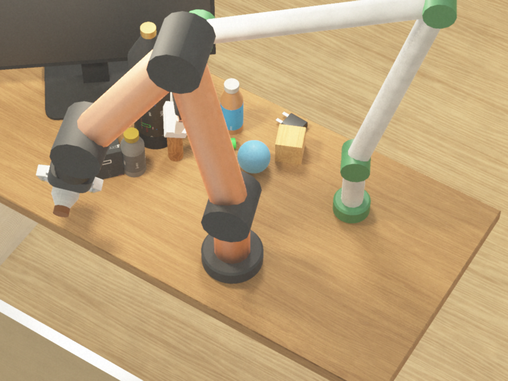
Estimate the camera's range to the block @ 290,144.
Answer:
9.4 feet.
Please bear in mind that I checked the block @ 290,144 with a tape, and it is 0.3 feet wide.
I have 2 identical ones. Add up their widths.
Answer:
0.6 feet.
